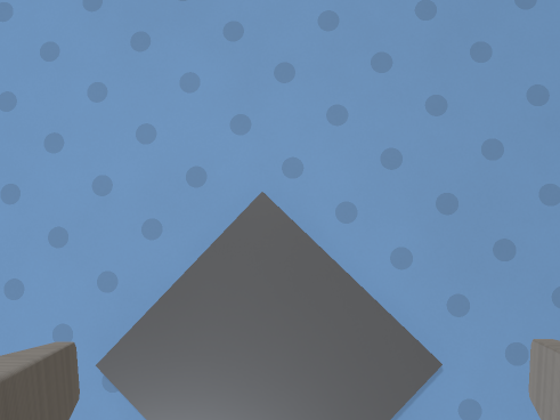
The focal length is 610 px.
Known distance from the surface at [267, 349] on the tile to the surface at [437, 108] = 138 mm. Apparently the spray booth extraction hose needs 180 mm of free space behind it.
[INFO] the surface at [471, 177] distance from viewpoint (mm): 286
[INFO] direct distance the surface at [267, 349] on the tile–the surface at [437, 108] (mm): 138
